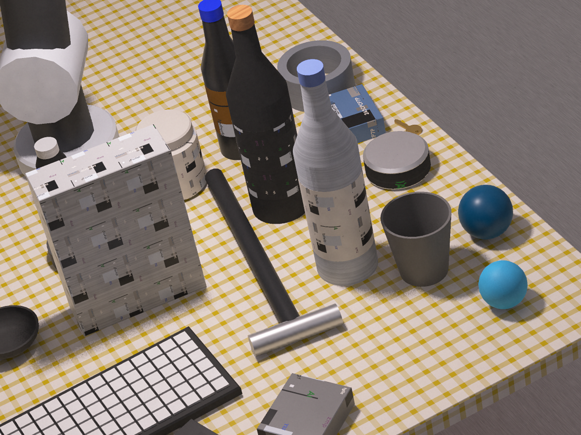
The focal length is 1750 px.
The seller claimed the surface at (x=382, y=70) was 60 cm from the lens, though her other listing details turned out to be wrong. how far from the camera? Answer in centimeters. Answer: 386
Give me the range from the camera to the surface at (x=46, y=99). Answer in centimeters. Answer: 227
